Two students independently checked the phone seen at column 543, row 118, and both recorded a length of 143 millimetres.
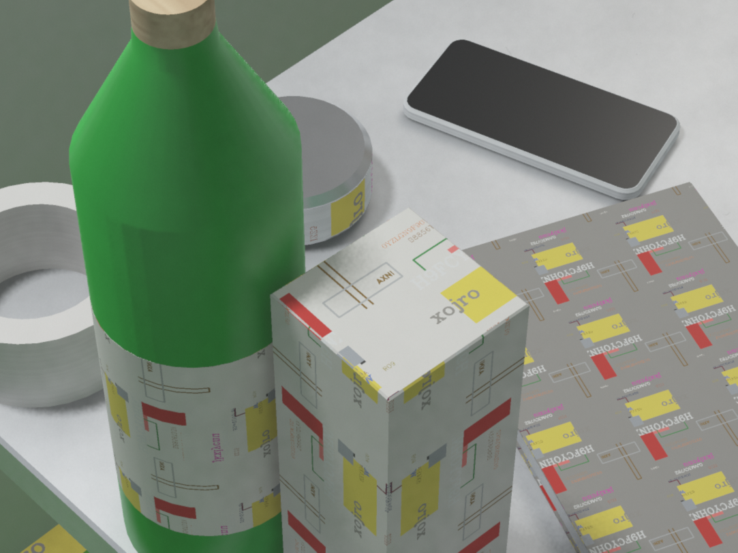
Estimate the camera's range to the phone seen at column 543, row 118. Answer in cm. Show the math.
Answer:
Actual span ≈ 14.3 cm, as given
Opposite edges: (425, 72), (660, 162)
Span in the image = √((660 − 425)² + (162 − 72)²) = 252 px
Focal length ≈ 1970 px
Depth = focal length × actual span ÷ span in the image = 1970 × 14.3 ÷ 252 = 111.8 cm
